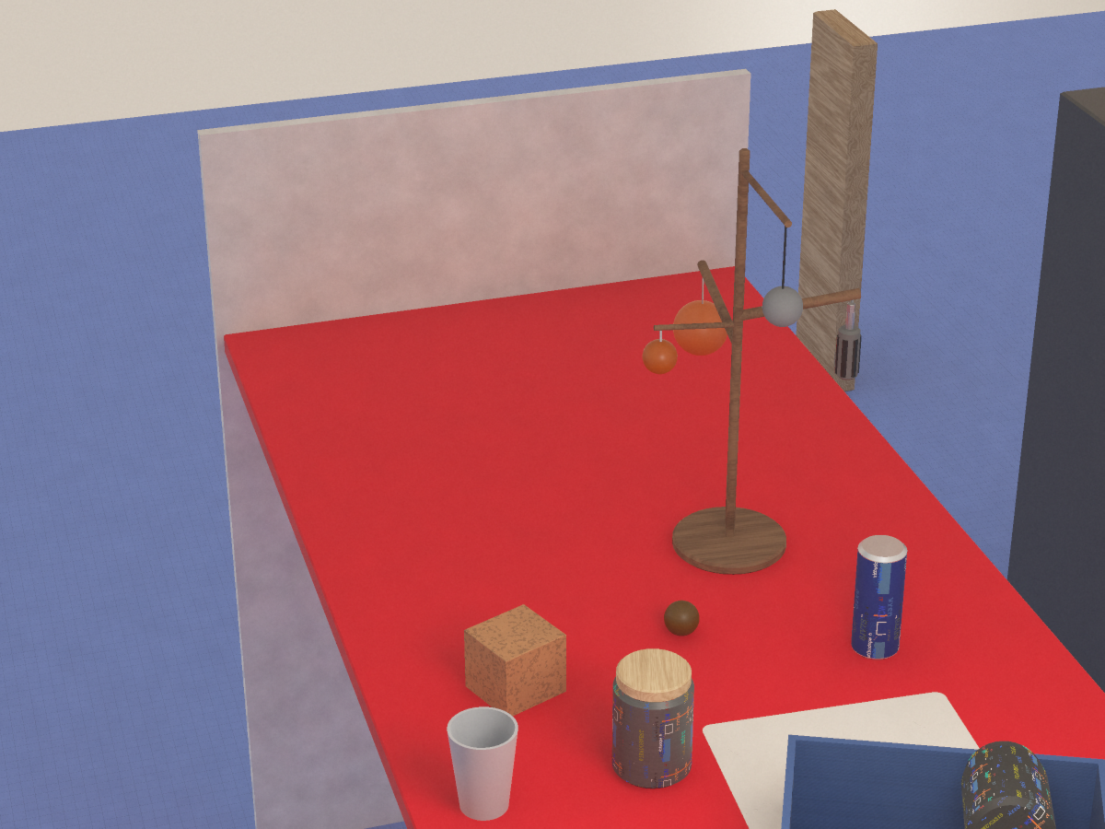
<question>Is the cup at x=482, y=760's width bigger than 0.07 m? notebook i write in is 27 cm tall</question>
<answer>No.</answer>
